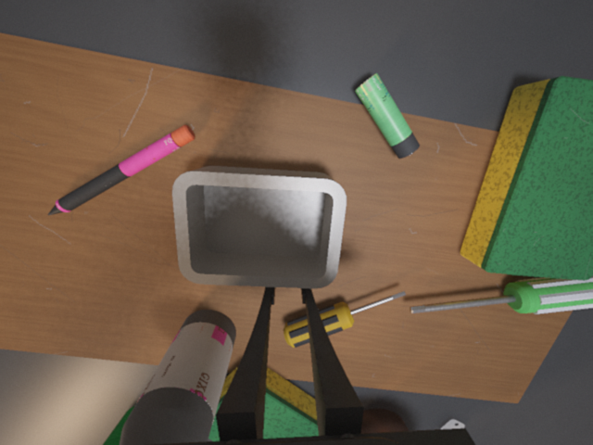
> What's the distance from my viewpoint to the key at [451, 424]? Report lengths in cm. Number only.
24.1
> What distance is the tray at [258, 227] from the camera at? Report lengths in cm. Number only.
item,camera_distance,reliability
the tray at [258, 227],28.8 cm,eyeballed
17.5
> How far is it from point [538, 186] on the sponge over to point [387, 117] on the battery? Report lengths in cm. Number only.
9.7
